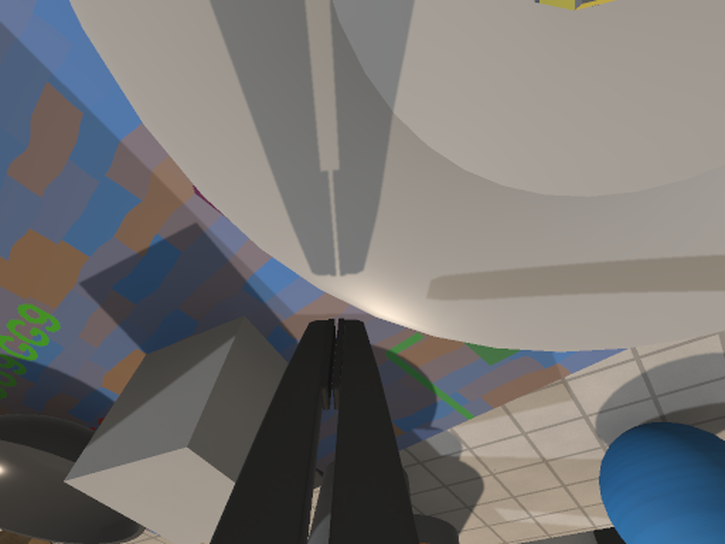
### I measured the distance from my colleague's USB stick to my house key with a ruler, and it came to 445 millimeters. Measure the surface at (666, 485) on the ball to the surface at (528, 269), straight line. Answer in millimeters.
Approx. 99 millimeters

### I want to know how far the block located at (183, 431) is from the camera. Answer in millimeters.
Approx. 118 millimeters

